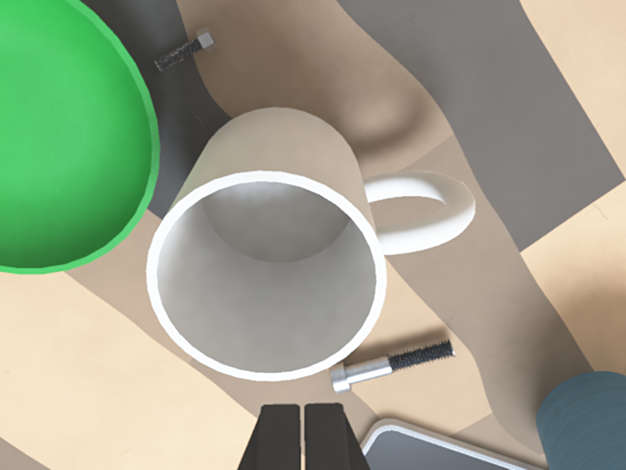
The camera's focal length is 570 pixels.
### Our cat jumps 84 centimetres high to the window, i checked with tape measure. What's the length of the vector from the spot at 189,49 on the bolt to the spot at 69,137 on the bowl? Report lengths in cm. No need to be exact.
Around 6 centimetres, point to point.

